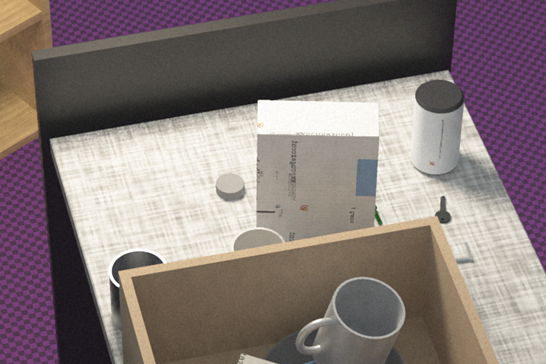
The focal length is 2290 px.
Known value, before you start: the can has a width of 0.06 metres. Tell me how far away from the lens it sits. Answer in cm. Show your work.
Real span = 6.0 cm (as stated)
Opposite edges: (412, 125), (460, 129)
Span in pixels = √((460 − 412)² + (129 − 125)²) = 48 px
Distance from the camera = focal length × real span ÷ span in pixels = 2290 × 6.0 ÷ 48 = 286.2 cm
